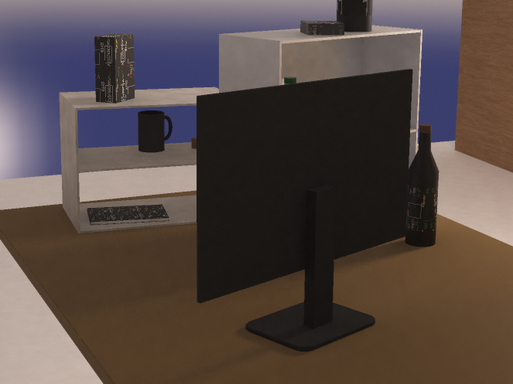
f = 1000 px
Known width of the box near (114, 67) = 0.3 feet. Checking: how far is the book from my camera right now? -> 7.5 feet
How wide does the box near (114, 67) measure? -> 0.3 feet
